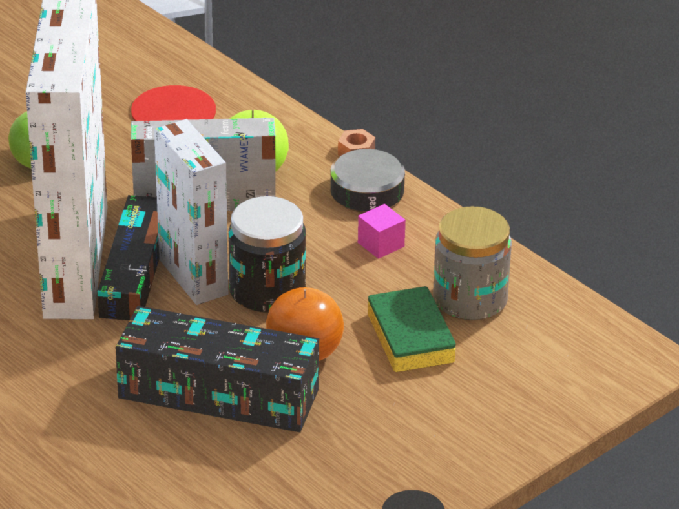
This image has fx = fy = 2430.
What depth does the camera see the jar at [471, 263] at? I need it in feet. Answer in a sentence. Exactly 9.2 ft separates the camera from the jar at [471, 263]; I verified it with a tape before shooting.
It's 9.2 ft away.
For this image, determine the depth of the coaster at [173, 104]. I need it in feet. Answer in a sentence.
That's 10.5 ft.
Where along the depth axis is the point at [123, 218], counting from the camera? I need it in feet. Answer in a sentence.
The depth is 9.7 ft.
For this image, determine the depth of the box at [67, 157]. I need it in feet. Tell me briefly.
8.9 ft.
